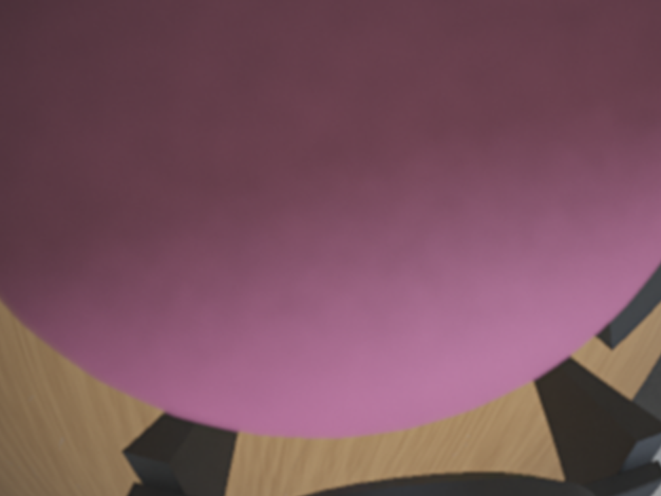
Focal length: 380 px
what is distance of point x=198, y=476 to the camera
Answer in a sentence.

Seen from the camera, point x=198, y=476 lies at a depth of 72 mm.

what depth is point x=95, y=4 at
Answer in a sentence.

The z-distance from the camera to point x=95, y=4 is 6 mm.

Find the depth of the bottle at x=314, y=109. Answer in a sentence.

Relative to the camera, the bottle at x=314, y=109 sits at a depth of 7 mm.

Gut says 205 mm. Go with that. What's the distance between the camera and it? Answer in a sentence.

The bottle at x=314, y=109 sits 7 mm from the camera.

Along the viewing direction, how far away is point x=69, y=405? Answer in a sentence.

The depth of point x=69, y=405 is 233 mm.

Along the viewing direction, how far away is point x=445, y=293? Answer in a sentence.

Measured from the camera, point x=445, y=293 is 10 mm away.

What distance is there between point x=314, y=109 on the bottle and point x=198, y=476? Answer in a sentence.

The straight-line distance between point x=314, y=109 on the bottle and point x=198, y=476 is 89 mm.

